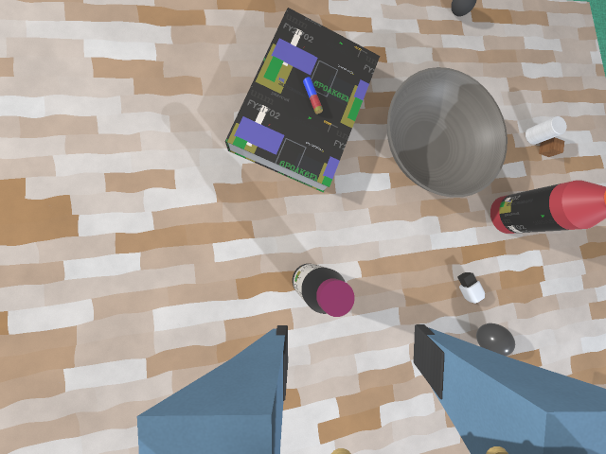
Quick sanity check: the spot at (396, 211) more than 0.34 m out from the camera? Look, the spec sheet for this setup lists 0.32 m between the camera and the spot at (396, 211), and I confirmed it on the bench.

nope

